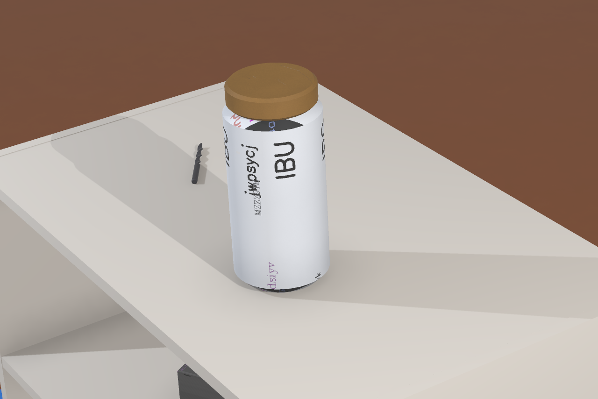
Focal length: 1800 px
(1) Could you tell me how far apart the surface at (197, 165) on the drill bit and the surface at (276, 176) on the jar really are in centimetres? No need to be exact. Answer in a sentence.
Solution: The direct distance between the surface at (197, 165) on the drill bit and the surface at (276, 176) on the jar works out to 21 centimeters.
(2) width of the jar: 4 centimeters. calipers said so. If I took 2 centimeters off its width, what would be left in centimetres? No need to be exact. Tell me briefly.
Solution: That would be 2 centimeters.
